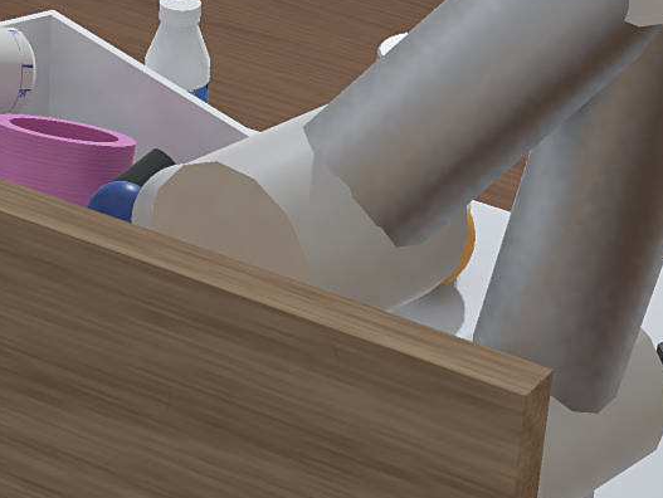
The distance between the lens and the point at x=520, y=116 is 1.128 metres.
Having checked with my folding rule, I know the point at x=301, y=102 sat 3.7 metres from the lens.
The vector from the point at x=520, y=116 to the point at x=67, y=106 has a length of 0.825 metres.
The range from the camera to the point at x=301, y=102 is 3.7 metres.
